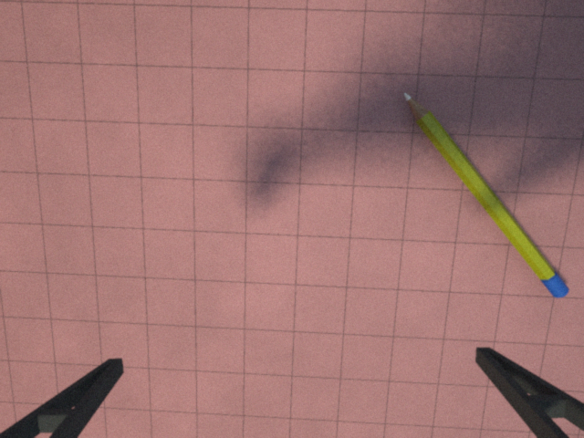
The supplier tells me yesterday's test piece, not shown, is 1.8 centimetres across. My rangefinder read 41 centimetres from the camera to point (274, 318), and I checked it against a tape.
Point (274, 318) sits 41 centimetres from the camera.
